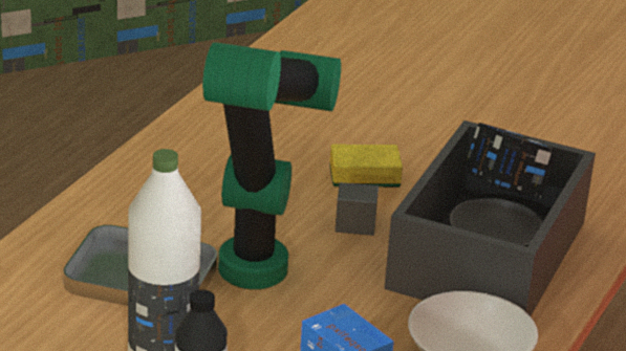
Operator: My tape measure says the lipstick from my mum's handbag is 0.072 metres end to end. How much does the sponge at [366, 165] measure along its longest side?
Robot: 0.11 metres
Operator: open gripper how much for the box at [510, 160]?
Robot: 0.08 metres
